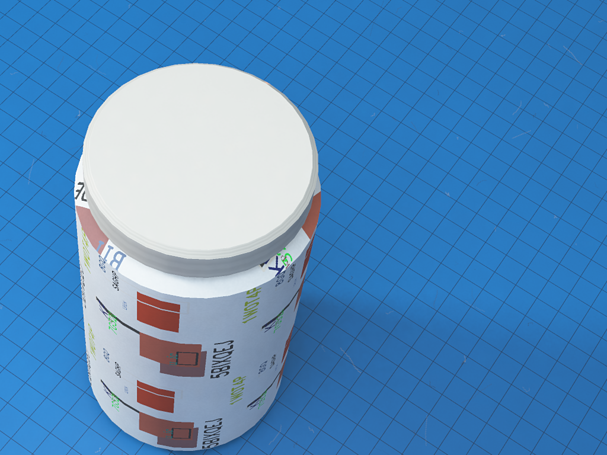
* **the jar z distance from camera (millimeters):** 370
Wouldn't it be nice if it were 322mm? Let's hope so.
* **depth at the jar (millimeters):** 370
